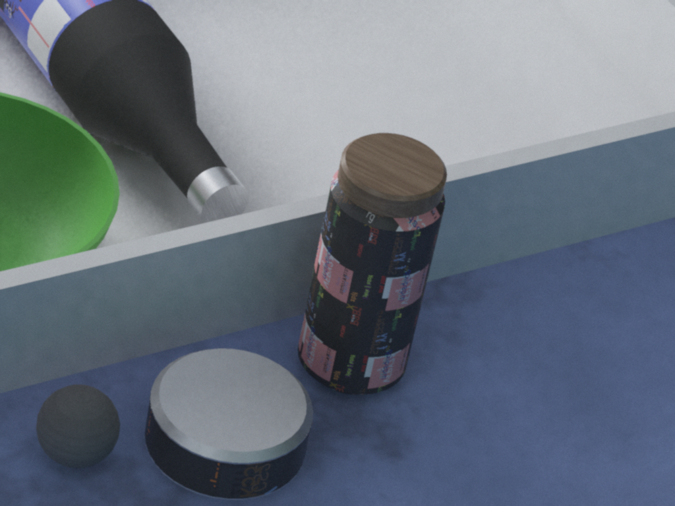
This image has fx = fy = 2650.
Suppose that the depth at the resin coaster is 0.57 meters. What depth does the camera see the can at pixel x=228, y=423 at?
1.35 meters

